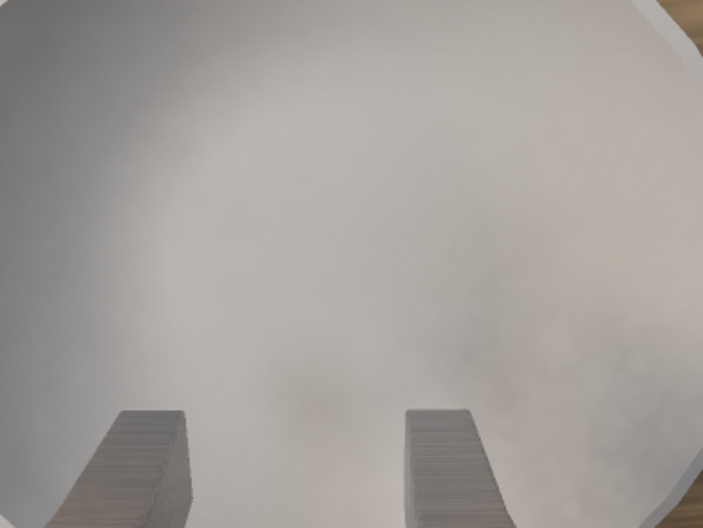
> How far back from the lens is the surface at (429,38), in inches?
6.4 inches
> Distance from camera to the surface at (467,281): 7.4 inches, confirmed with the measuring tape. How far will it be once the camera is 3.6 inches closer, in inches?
3.8 inches
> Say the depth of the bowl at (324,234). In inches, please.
7.2 inches
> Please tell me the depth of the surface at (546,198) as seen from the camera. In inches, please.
7 inches
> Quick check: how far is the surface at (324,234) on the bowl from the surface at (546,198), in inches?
1.9 inches
